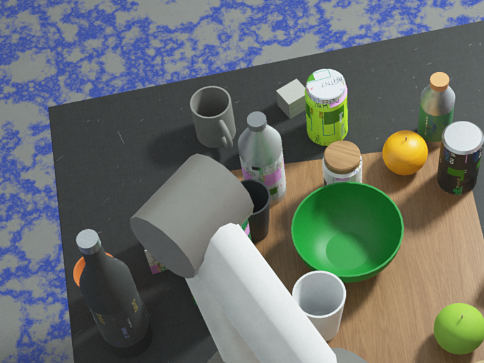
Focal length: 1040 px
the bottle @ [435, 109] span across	0.05 m
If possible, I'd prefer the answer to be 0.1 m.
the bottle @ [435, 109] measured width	0.05 m
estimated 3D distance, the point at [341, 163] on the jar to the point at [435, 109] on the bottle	0.19 m
